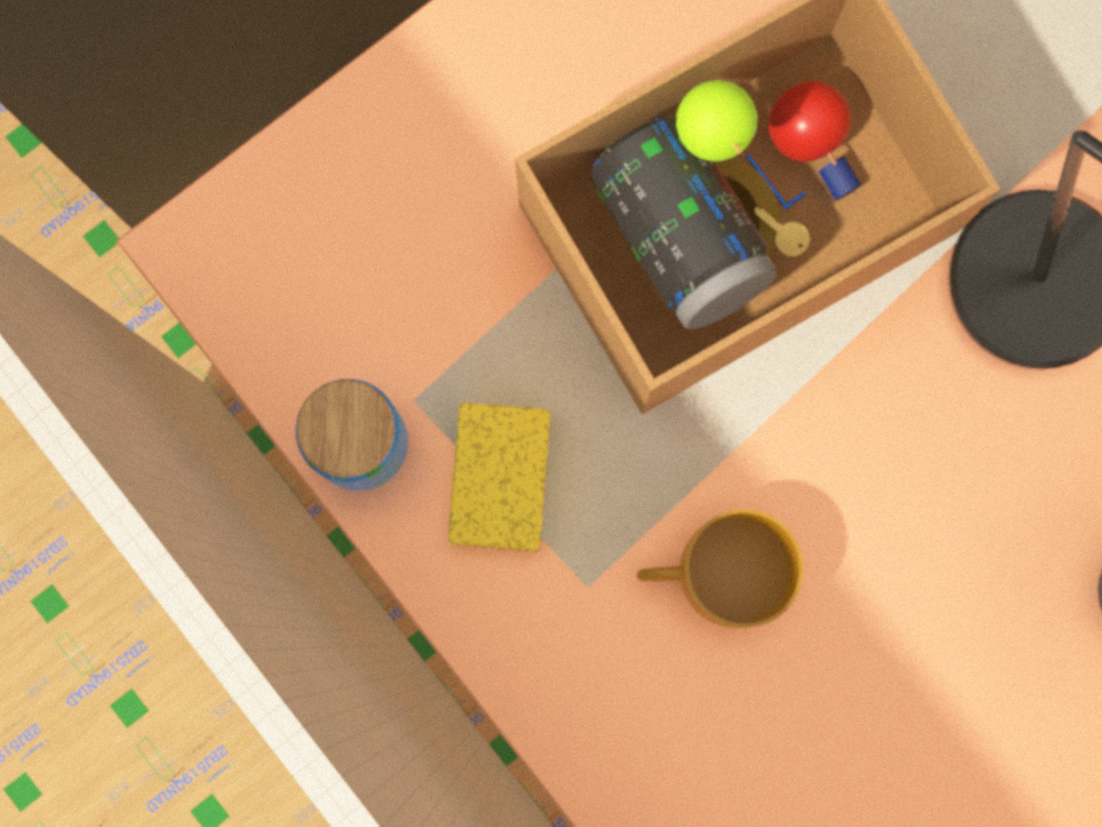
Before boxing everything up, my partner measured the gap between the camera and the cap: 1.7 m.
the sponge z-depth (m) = 1.7
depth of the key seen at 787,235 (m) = 1.7
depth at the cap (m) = 1.7
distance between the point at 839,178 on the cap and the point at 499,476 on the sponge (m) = 0.4
